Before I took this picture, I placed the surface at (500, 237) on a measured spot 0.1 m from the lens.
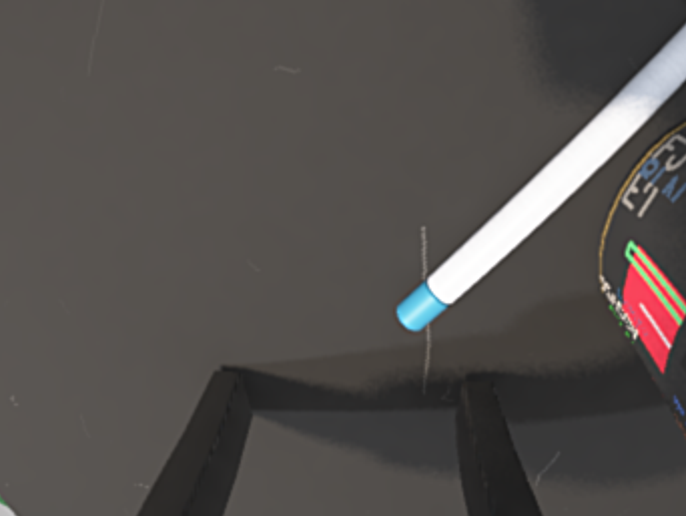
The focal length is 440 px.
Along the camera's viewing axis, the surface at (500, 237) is 0.1 m out.
